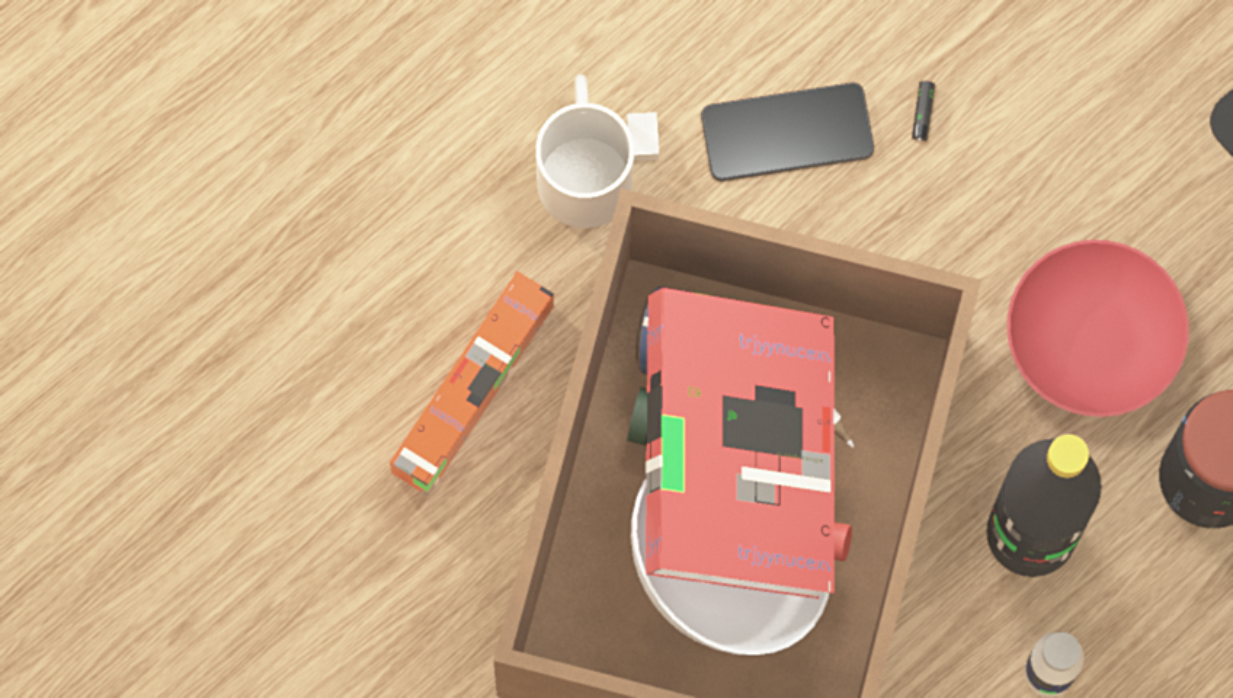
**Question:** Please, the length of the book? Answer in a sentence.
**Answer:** It's 0.23 m long.

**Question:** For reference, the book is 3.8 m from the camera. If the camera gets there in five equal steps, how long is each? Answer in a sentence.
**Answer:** It works out to 0.76 m.

